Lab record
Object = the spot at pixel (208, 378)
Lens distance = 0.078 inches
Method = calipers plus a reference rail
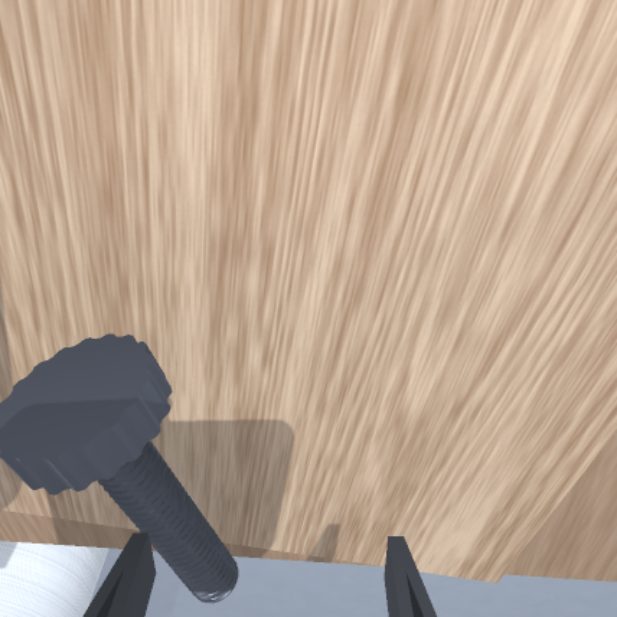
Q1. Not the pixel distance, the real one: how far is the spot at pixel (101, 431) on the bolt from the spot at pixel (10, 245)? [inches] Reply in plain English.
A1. Close to 1.9 inches.

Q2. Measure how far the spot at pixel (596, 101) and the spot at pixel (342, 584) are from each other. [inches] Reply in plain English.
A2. roughly 63.6 inches

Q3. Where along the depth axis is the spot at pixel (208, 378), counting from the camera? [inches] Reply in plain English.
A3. It looks closer to 5.9 inches, so I'd double-check that 0.078 inches.

